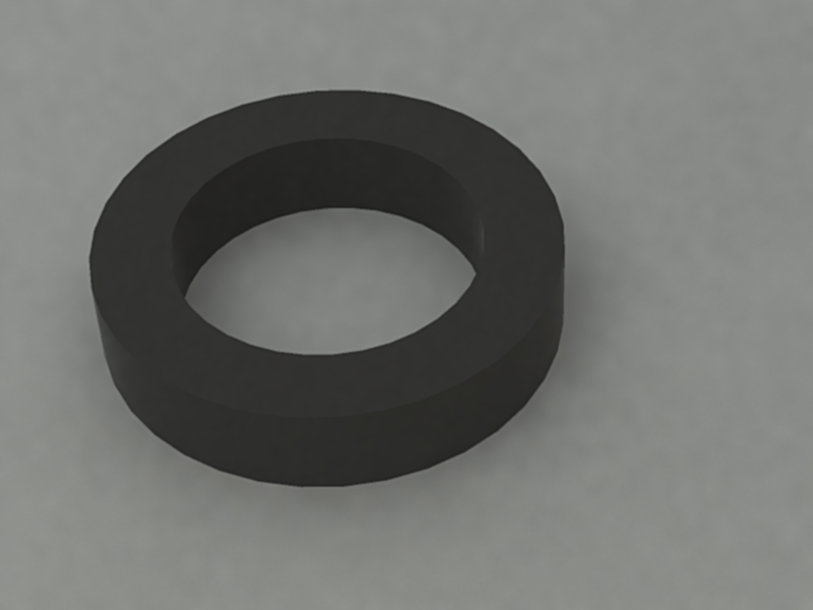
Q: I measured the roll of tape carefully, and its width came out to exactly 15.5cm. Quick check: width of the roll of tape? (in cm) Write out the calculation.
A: Physical size = 15.5 cm (from the question)
There's nothing to calculate: the width is 15.5 cm.
